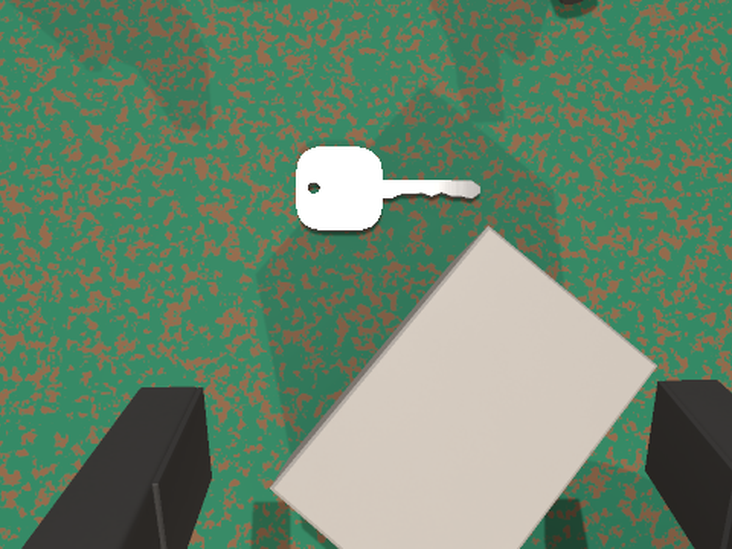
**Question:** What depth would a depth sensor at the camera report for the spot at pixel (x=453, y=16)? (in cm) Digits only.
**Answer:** 23.4

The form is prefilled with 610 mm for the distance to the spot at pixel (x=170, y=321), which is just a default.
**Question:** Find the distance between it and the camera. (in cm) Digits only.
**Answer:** 21.7

